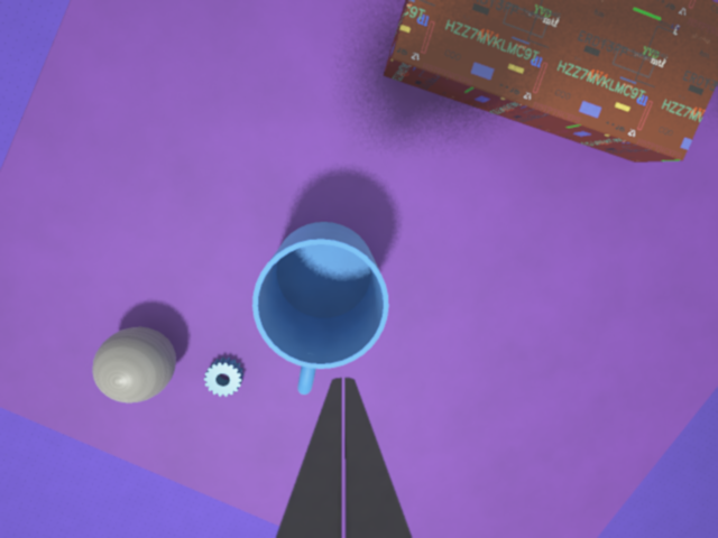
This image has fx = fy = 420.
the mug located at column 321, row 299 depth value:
347 mm
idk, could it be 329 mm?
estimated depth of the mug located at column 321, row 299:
347 mm
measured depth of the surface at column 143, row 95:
309 mm
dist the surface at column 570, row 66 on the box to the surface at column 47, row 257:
405 mm
